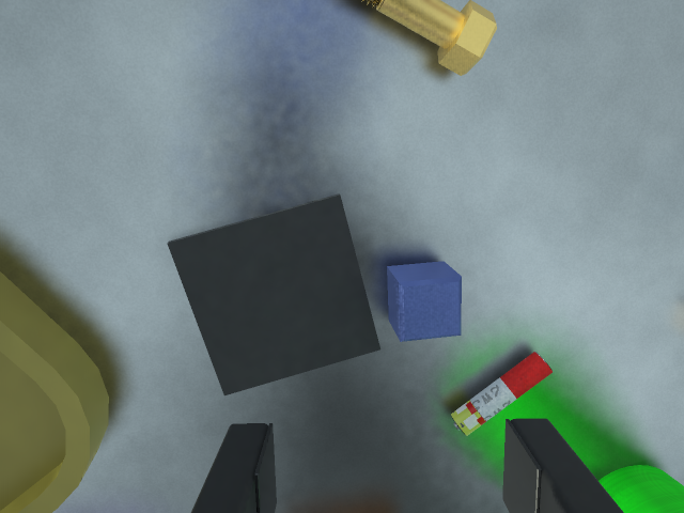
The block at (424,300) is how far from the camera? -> 172 mm
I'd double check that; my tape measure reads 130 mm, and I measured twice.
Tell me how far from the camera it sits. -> 130 mm
